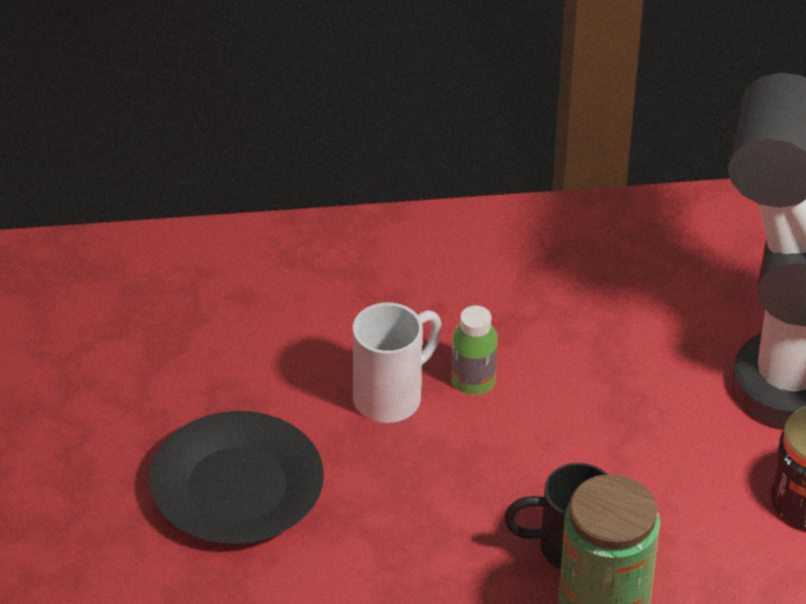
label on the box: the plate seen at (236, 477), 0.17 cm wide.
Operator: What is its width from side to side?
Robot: It looks closer to 0.17 m, so I'd double-check that 0.17 cm.
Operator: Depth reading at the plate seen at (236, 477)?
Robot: 2.93 m
